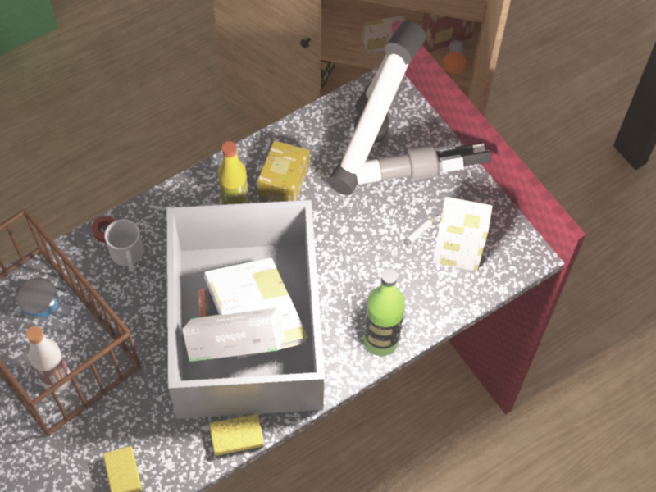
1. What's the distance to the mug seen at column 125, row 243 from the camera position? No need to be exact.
9 feet
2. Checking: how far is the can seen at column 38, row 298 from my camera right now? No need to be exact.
8 feet
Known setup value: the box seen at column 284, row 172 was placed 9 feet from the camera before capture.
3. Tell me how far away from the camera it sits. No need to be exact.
9 feet
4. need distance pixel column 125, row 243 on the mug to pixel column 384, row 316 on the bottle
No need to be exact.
2 feet
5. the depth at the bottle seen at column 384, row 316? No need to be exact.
8 feet
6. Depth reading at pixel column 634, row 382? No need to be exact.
12 feet
